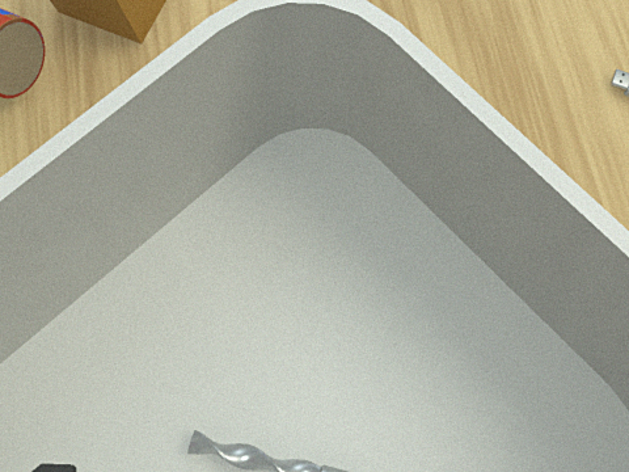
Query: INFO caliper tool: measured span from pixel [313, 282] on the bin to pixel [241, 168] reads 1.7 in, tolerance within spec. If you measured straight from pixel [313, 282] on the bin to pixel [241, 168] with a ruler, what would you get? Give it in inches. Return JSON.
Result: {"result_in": 1.7}
